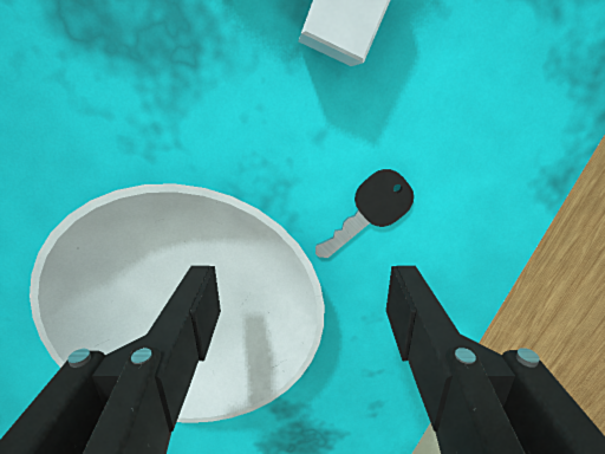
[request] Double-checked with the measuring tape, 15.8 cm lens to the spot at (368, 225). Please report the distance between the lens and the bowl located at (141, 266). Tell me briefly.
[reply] 15.4 cm from the camera.
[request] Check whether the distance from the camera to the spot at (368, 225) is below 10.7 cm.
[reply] no
